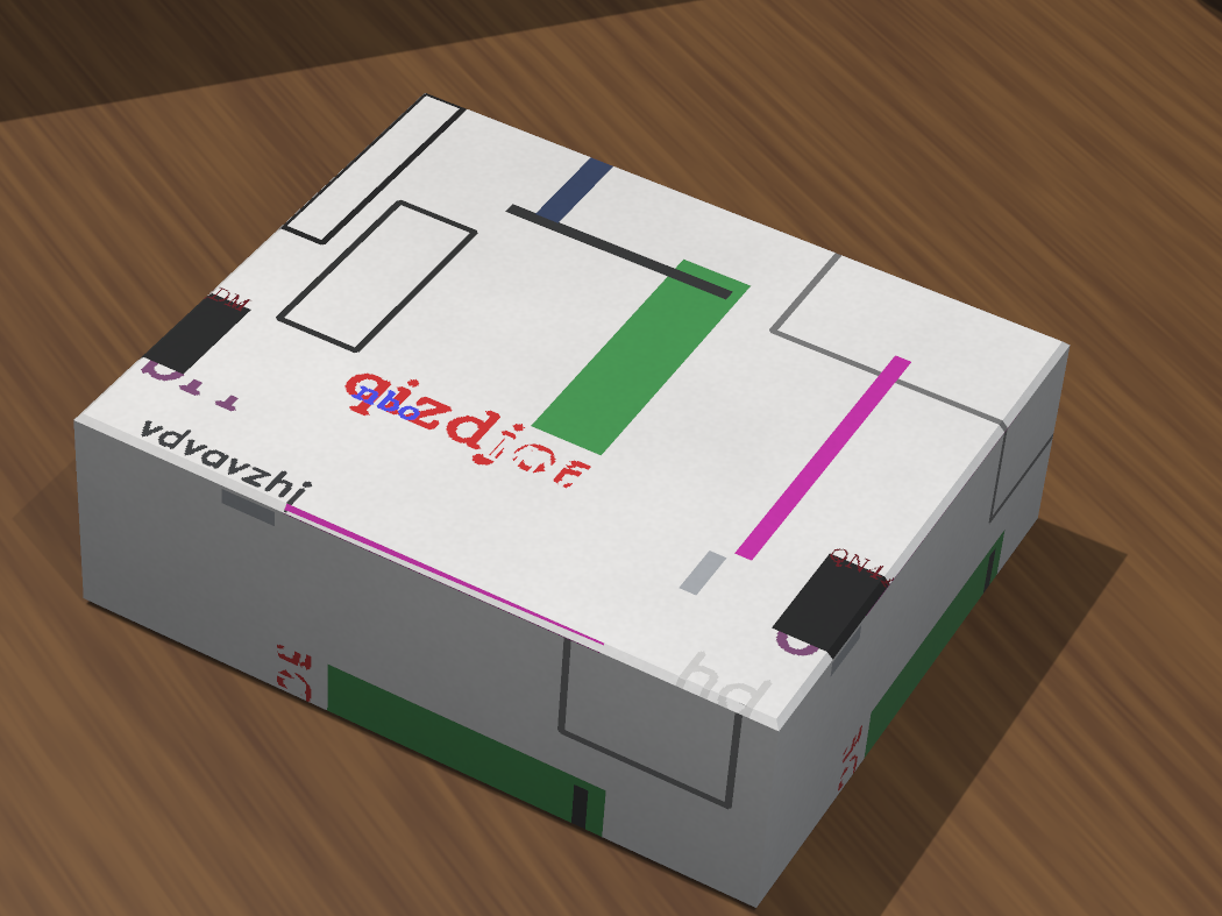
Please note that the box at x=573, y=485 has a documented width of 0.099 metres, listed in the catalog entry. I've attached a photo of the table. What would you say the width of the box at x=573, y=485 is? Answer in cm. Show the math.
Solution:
Physical size = 9.9 cm (from the question)
Answer: 9.9 cm
